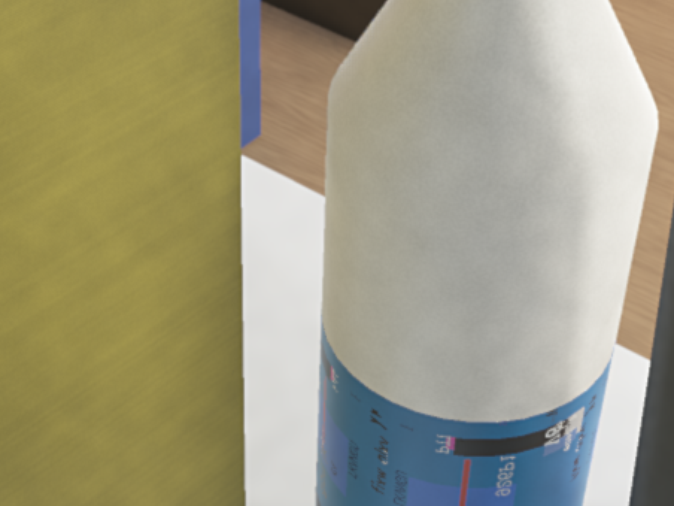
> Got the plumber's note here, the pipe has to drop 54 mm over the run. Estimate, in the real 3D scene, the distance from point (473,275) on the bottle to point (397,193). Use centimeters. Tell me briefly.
Somewhere around 3 cm.
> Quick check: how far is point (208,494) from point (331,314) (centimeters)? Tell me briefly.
My estimate is 6.5 cm.
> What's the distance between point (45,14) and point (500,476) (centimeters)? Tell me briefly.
Estimated: 20.9 cm.
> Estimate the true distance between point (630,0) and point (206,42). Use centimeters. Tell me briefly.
Approximately 181.3 cm.
